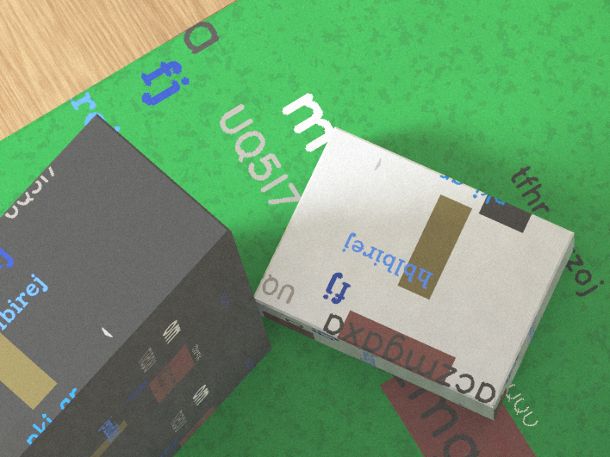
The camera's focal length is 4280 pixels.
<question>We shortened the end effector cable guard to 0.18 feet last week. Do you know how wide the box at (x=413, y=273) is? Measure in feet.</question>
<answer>0.3 feet</answer>
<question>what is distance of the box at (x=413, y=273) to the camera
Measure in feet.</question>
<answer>5 feet</answer>
